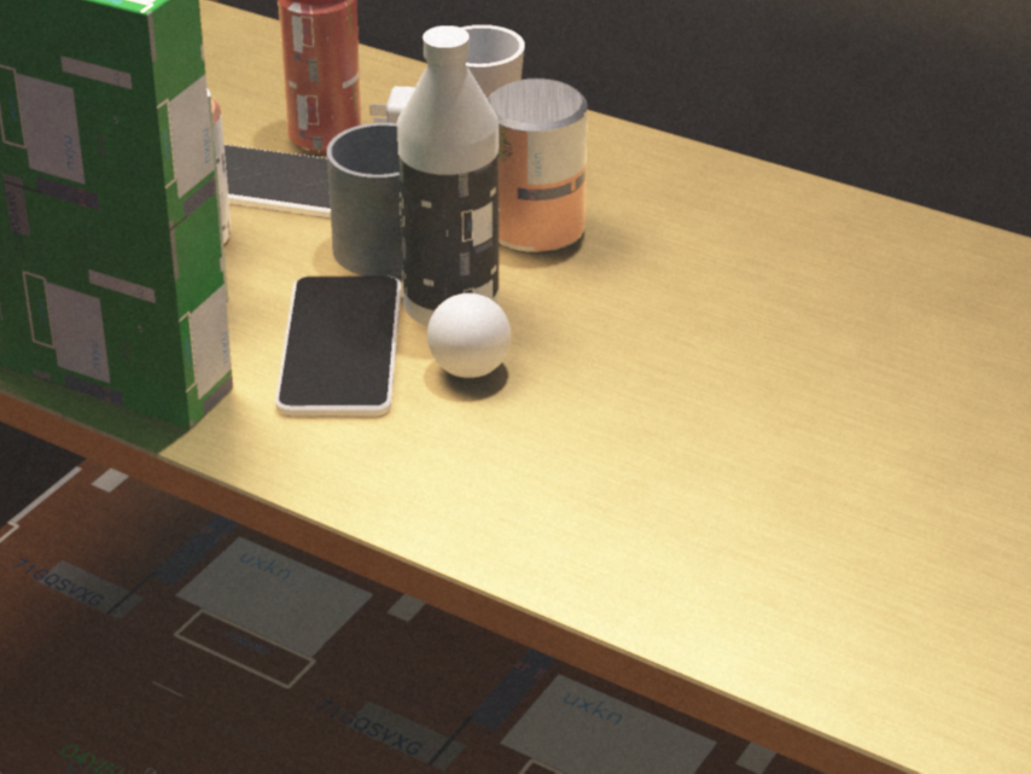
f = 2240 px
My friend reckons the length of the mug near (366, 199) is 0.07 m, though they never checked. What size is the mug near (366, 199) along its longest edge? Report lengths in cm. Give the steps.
Distance: about 163.5 cm
Opposite edges: (361, 126), (366, 274)
Span in the image = sqrt((366 - 361)^2 + (274 - 126)^2) = 148 px
Actual span = distance * span in the image / focal length = 163.5 * 148 / 2240 = 10.8 cm
